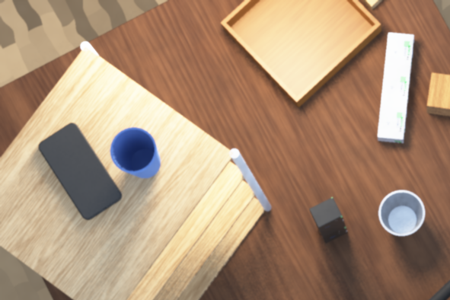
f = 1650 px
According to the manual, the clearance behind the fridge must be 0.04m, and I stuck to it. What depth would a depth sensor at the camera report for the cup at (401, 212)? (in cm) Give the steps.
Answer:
True span ≈ 8.0 cm
Edges: (379, 213), (424, 213)
Span in the image = 424 − 379 = 45 px
Depth = focal length × true span ÷ span in the image = 1650 × 8.0 ÷ 45 = 293.3 cm
